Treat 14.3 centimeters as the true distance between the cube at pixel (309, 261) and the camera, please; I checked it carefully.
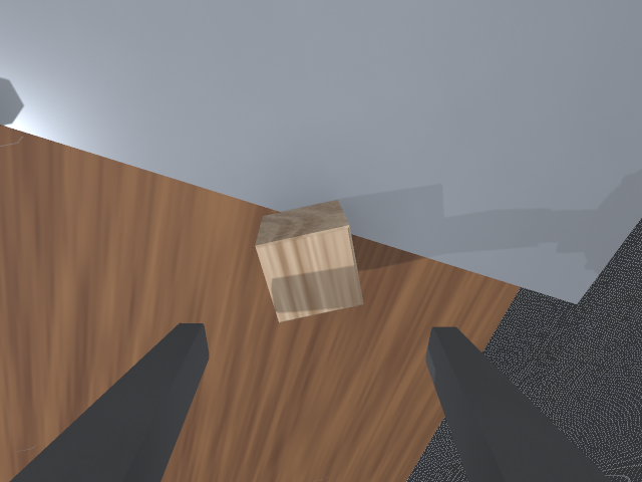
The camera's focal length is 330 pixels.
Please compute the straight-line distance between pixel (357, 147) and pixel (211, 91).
7.3 centimeters
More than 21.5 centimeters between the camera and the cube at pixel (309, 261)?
nope
